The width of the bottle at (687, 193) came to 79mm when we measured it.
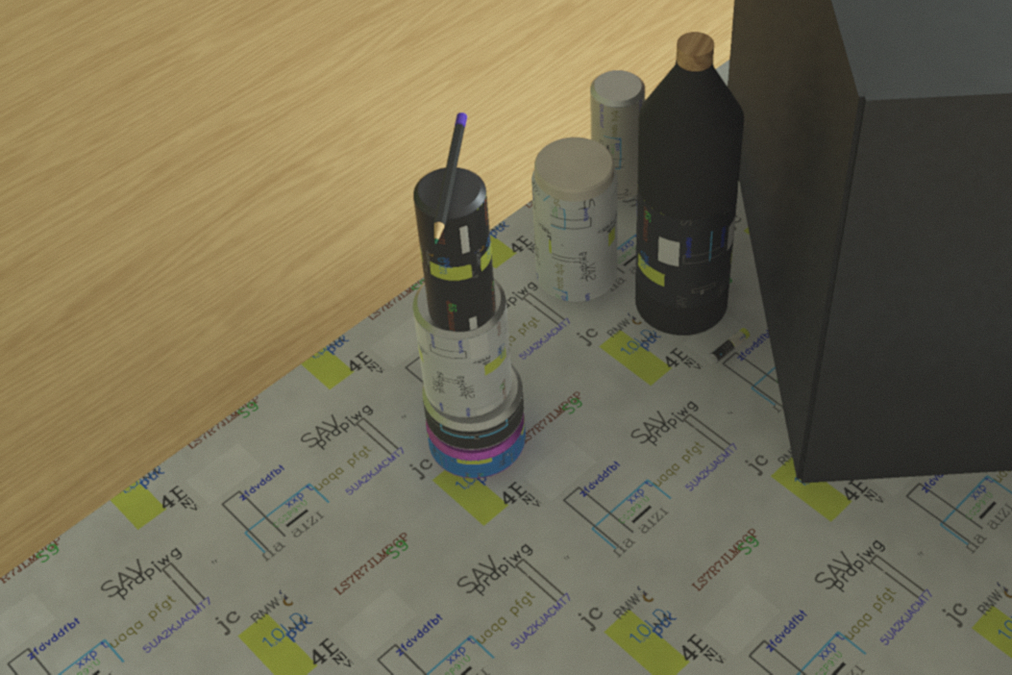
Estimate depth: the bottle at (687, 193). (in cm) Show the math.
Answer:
Actual span = 7.9 cm (your figure)
Endpoints: (637, 179), (737, 187)
Apparent span = sqrt((737 - 637)^2 + (187 - 179)^2) = 100 px
Focal length ≈ 1490 px
Distance from the camera = focal length * actual span / apparent span = 1490 * 7.9 / 100 = 117.7 cm
